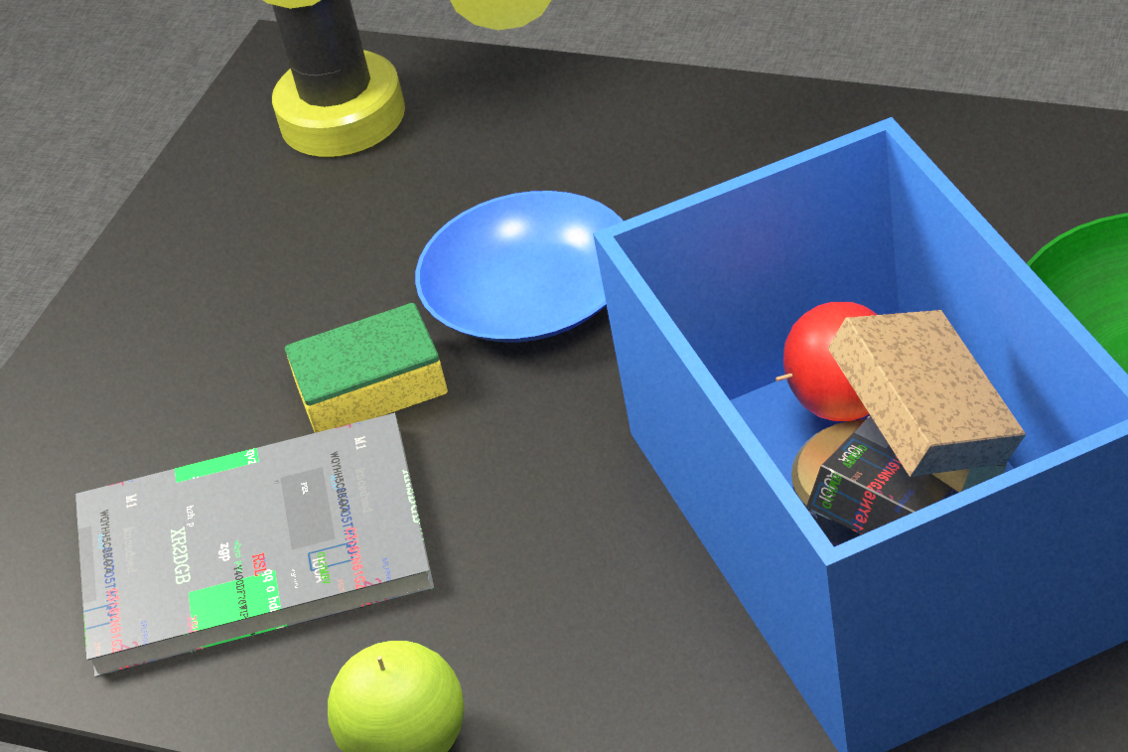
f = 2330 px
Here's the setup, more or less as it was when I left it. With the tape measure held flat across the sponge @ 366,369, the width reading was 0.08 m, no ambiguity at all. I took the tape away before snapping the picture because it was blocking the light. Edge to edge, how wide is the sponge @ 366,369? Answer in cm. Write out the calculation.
Physical span = 8.0 cm (given)
No estimate is needed, so the answer is 8.0 cm.
